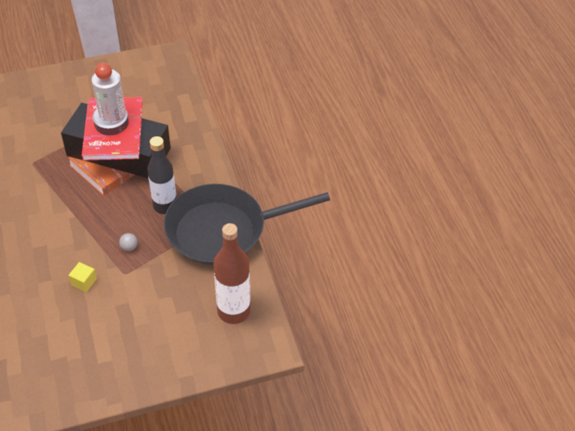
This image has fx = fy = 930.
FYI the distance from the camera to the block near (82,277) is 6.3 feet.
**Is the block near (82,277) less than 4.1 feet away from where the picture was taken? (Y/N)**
N.

